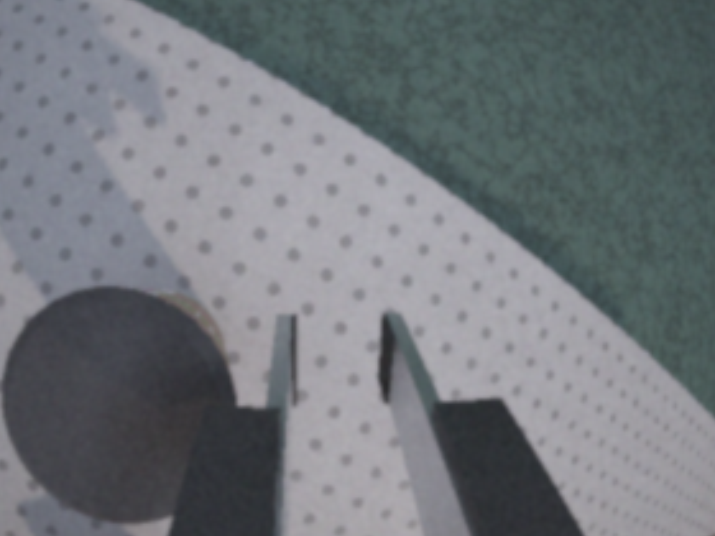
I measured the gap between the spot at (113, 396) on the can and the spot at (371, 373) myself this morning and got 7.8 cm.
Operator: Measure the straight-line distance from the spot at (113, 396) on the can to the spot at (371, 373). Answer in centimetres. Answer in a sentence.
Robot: It's 7.8 centimeters.
